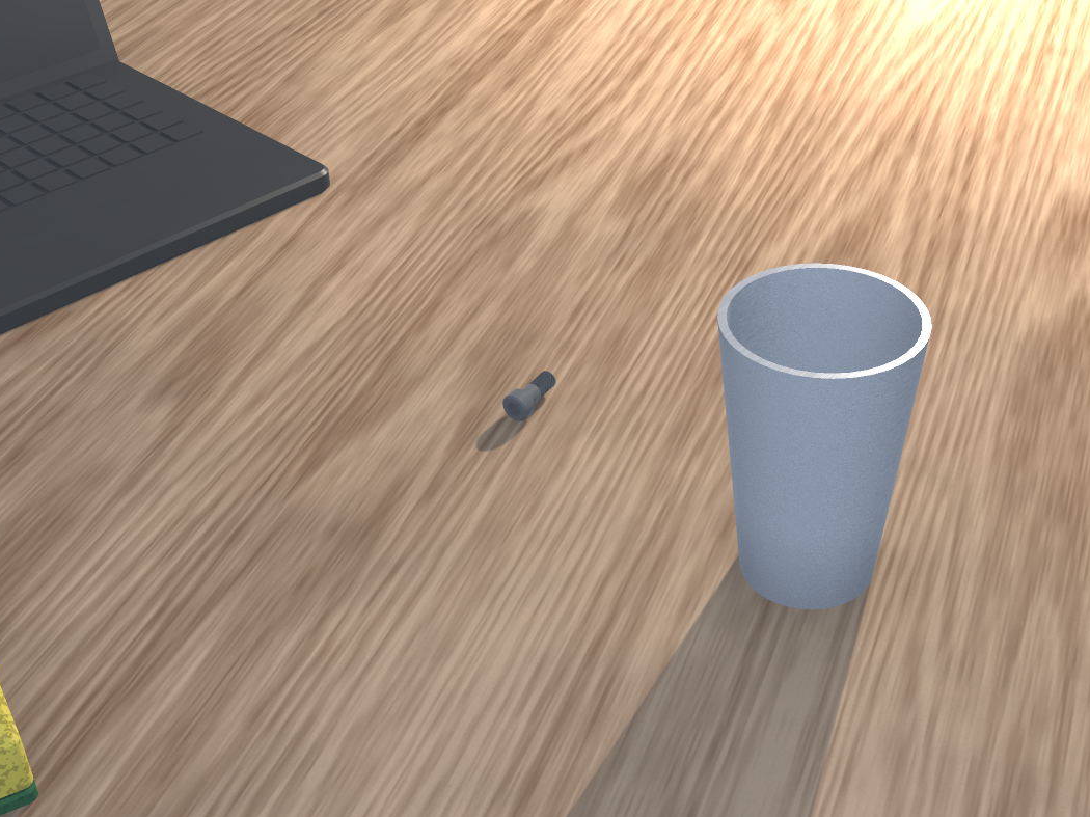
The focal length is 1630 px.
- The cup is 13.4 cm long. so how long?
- 13.4 cm.
